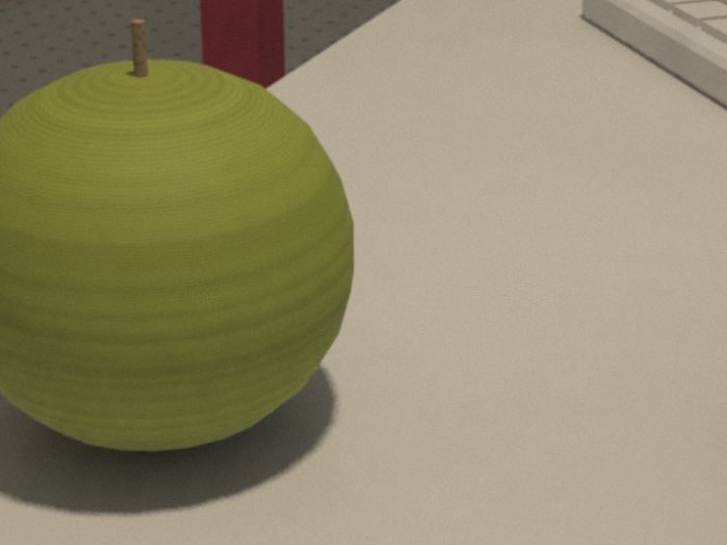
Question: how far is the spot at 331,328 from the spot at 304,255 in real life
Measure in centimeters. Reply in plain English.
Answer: roughly 2 centimetres

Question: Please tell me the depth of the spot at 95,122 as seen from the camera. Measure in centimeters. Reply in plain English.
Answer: 27.6 centimetres, roughly.

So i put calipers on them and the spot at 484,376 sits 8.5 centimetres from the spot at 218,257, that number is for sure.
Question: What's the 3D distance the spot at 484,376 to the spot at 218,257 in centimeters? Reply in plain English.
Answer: 8.5 centimetres

